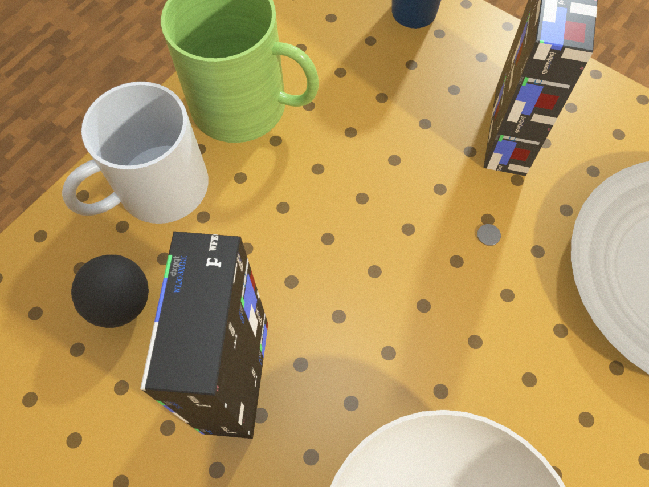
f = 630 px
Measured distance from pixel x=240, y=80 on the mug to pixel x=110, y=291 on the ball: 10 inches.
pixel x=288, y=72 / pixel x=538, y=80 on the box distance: 13.2 inches
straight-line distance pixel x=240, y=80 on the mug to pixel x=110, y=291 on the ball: 10 inches
